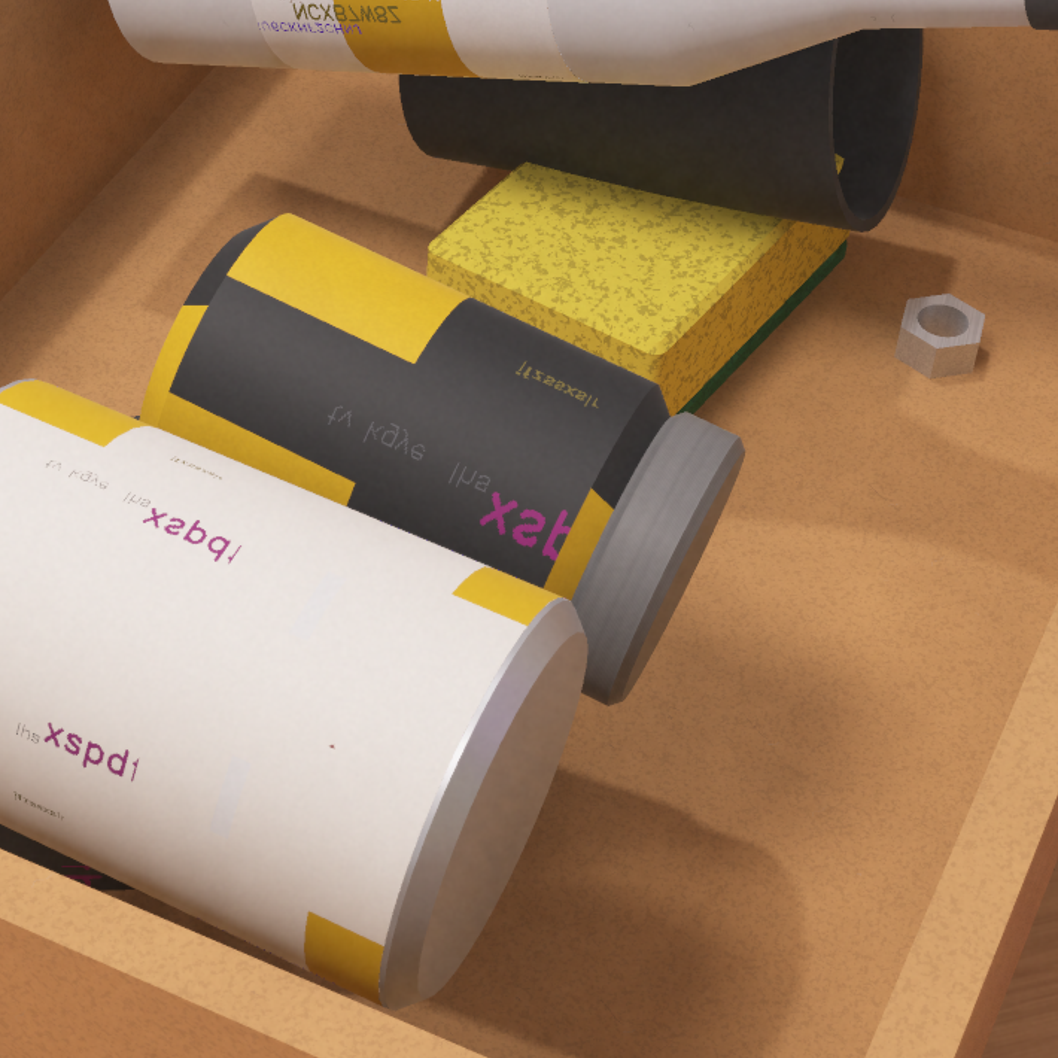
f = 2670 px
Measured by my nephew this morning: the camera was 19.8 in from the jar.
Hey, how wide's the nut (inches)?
0.8 in
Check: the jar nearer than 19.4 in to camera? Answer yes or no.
no
